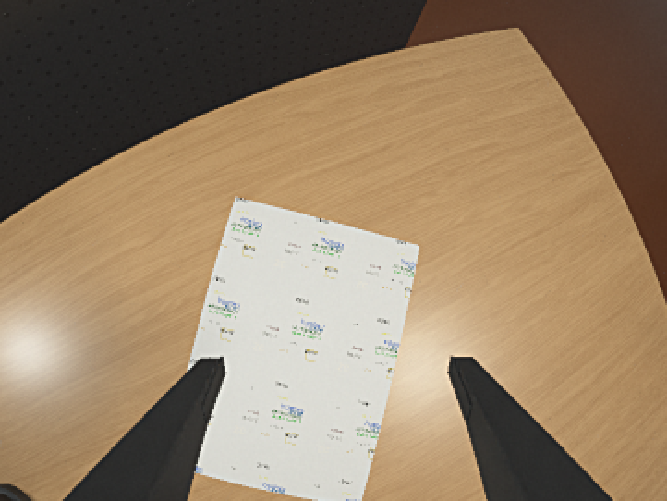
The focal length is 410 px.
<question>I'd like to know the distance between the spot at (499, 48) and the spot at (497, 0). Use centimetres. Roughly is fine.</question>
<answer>160 cm</answer>
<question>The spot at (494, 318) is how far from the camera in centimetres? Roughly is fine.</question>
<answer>44 cm</answer>
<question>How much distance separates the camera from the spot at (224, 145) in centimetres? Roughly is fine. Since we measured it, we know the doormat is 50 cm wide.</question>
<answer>44 cm</answer>
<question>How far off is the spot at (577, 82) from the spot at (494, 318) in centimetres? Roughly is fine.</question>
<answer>181 cm</answer>
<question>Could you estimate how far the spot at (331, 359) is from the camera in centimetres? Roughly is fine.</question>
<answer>41 cm</answer>
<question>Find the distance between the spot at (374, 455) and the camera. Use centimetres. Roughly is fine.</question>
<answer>39 cm</answer>
